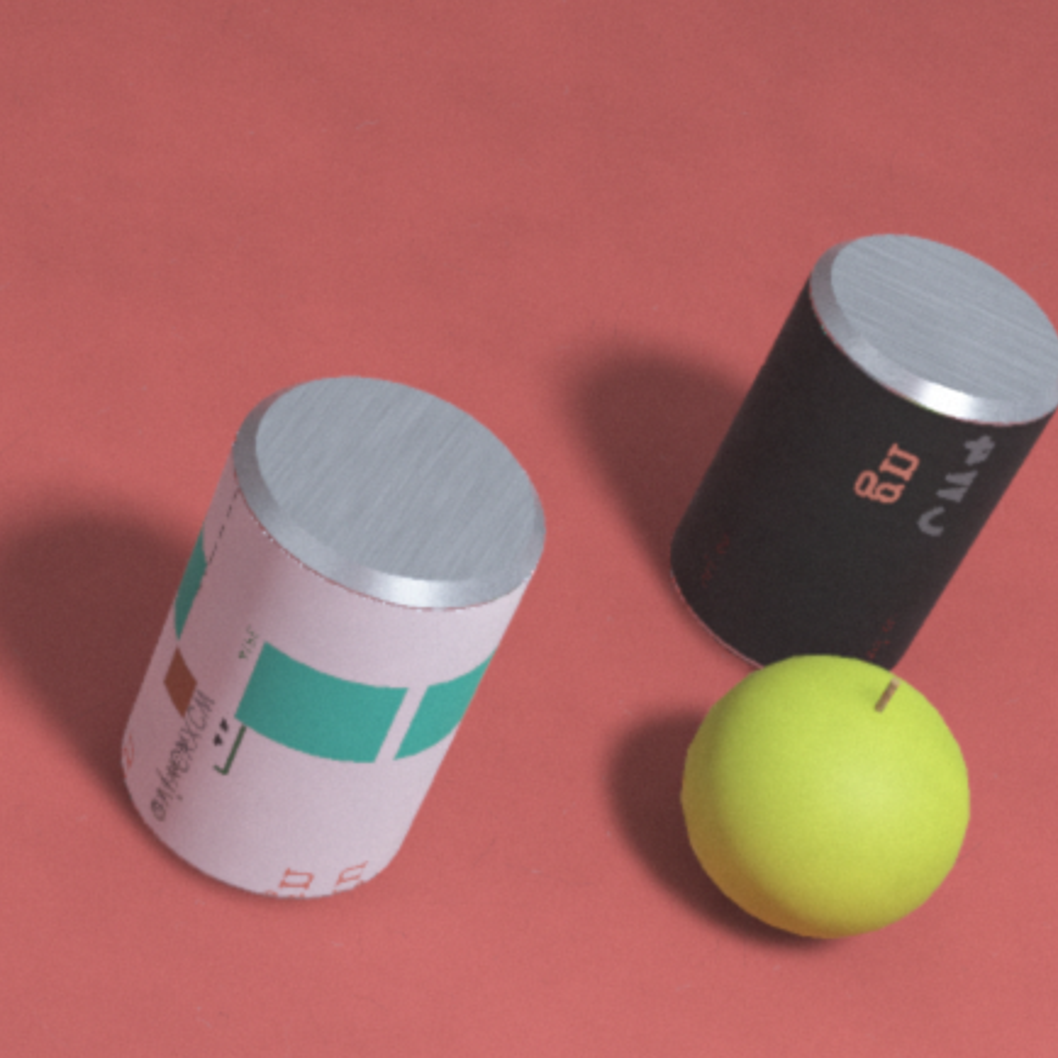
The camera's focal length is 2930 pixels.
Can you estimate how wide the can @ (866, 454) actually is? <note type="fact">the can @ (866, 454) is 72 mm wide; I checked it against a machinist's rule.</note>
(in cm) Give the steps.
Actual size = 7.2 cm (your figure)
No estimate is needed, so the answer is 7.2 cm.
